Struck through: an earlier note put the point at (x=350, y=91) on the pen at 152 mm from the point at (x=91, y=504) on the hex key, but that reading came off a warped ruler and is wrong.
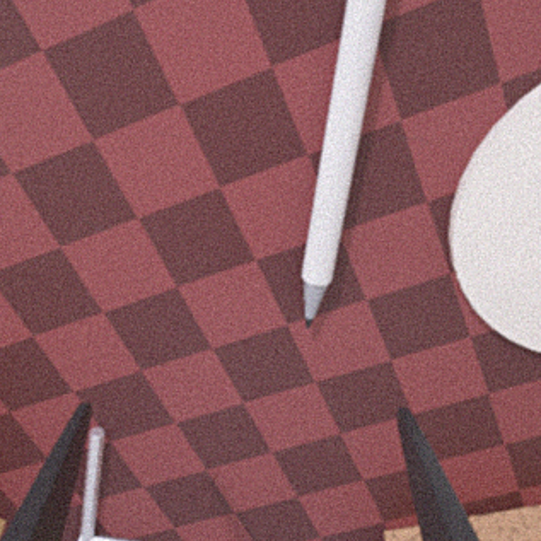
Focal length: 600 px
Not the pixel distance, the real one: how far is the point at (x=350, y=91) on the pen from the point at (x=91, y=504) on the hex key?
187 mm
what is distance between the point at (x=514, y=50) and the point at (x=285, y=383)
127 mm
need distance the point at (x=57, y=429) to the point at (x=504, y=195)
173 mm
